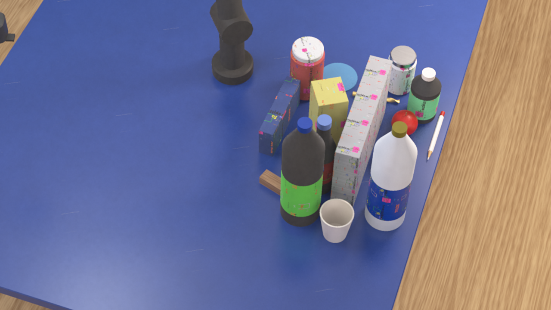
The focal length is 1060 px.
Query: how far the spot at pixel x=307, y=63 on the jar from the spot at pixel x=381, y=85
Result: roughly 0.2 m
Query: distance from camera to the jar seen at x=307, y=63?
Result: roughly 2.42 m
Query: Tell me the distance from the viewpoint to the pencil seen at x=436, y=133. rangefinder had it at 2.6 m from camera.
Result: 2.6 m
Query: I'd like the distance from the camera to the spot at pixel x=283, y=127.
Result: roughly 2.58 m
